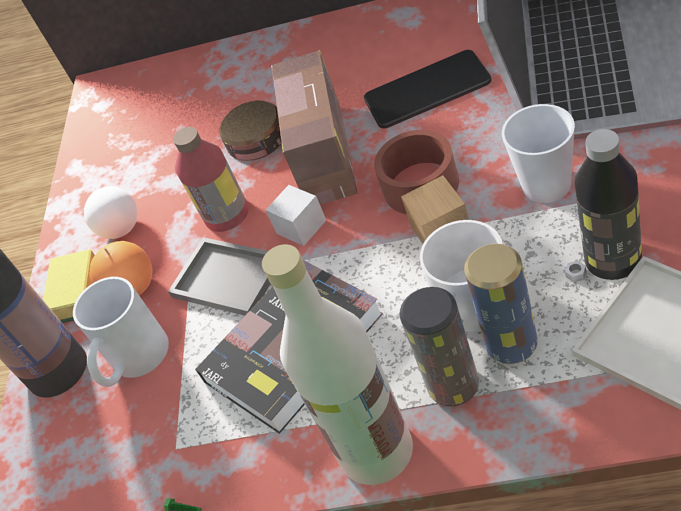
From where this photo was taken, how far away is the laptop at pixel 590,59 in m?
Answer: Estimated at 1.207 metres.
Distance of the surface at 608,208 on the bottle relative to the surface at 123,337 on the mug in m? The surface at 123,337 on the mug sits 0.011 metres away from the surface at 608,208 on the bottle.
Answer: That 0.011 metres doesn't fit this picture. I'd estimate 0.521 metres.
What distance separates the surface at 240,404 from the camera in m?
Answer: About 1.031 metres from the camera.
